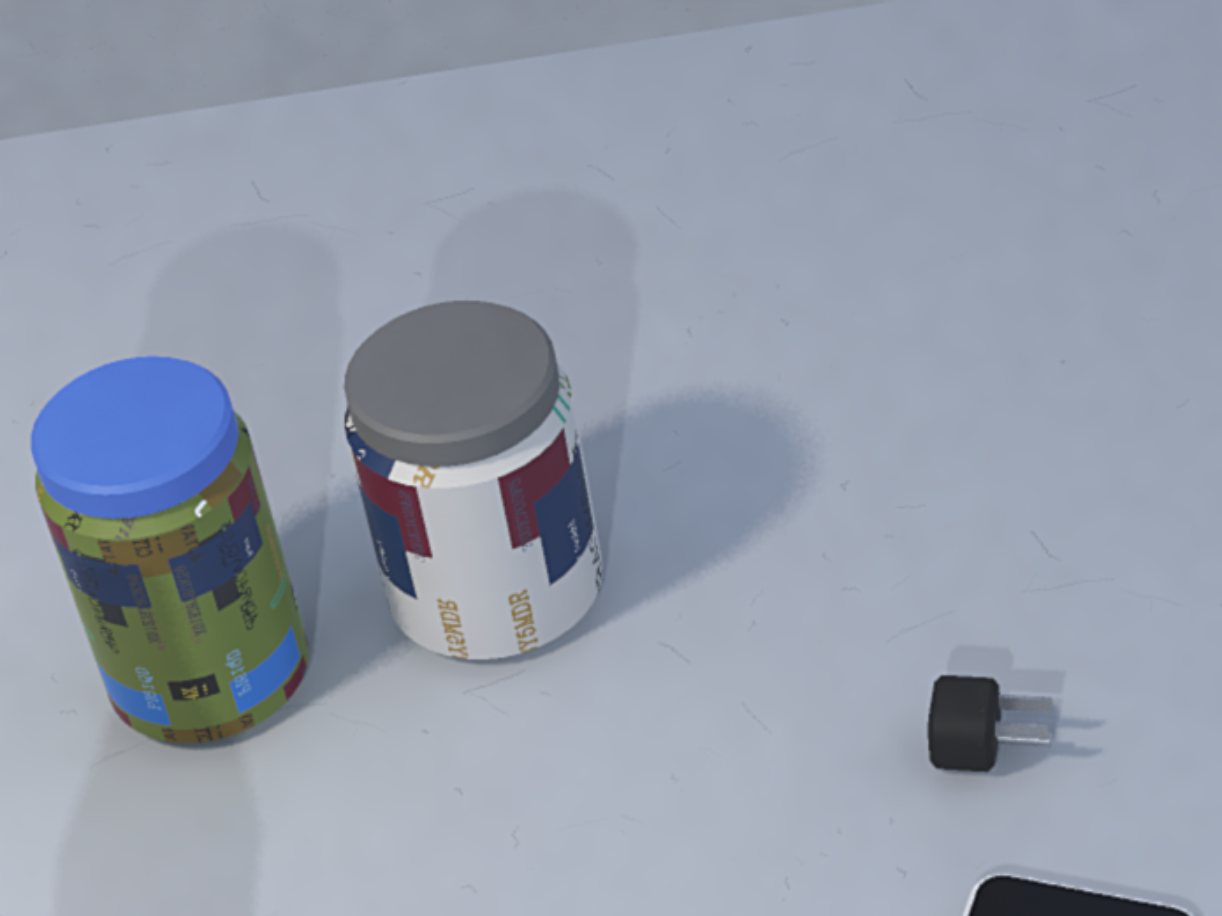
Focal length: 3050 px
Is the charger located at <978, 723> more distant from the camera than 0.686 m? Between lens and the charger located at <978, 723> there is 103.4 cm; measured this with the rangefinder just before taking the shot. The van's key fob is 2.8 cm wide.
yes
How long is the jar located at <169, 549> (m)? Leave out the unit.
0.141
